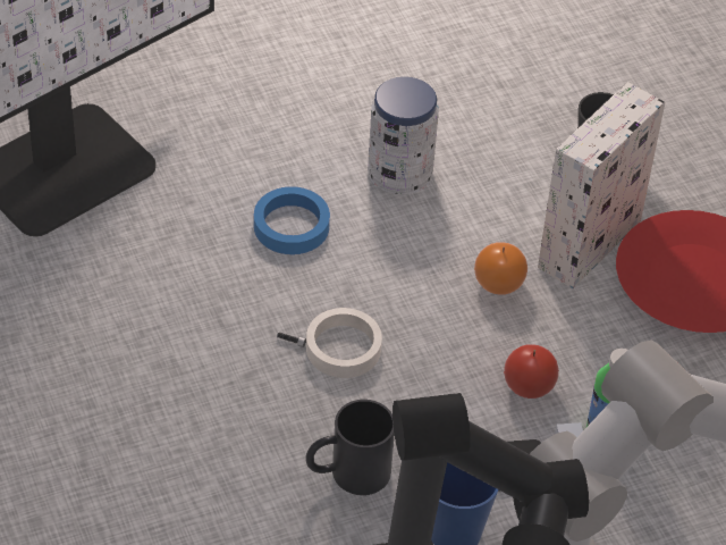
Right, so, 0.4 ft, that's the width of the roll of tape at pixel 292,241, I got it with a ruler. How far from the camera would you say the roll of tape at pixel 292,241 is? approx. 11.1 ft
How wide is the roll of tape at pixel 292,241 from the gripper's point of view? 0.4 ft
